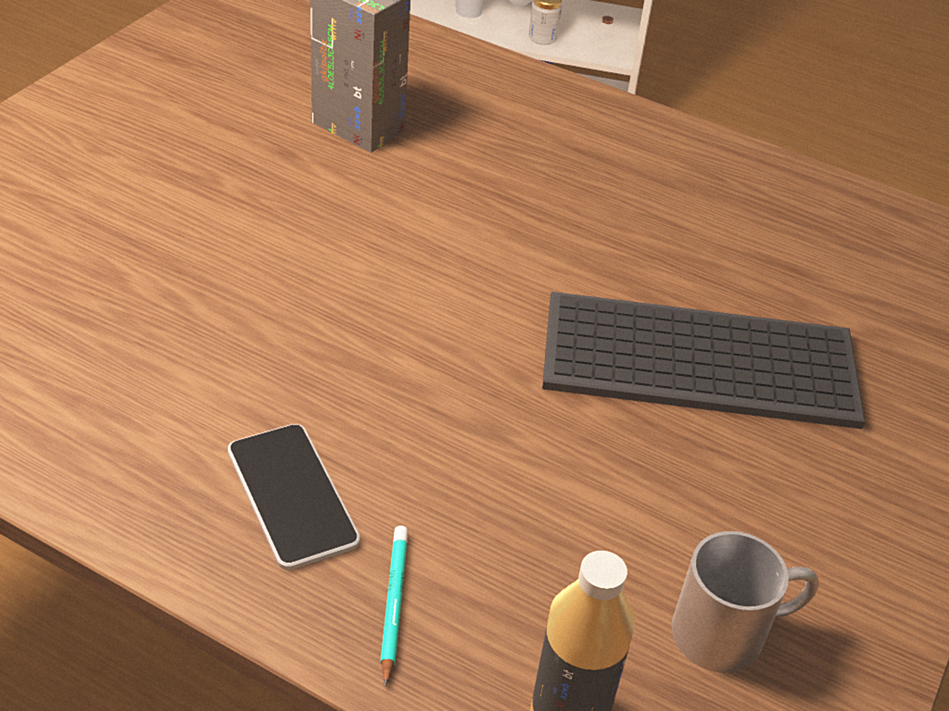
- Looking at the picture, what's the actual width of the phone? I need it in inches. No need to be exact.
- 3 in
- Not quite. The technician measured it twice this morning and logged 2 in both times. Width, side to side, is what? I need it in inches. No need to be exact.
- 2 in
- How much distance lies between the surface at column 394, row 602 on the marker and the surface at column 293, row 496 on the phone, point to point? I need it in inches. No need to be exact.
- 4 in
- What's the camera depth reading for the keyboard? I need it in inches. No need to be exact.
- 35 in
